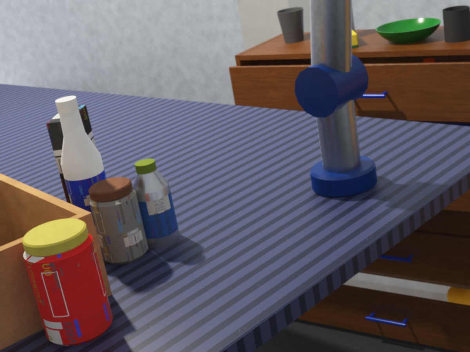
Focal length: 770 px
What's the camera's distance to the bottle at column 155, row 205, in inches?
Around 44.2 in.

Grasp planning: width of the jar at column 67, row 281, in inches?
Around 3.2 in, I'd say.

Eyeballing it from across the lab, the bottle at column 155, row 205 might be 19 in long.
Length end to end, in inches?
Probably 5.2 in.

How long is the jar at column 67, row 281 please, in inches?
Probably 5.9 in.

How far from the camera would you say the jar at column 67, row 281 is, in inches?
35 in from the camera.

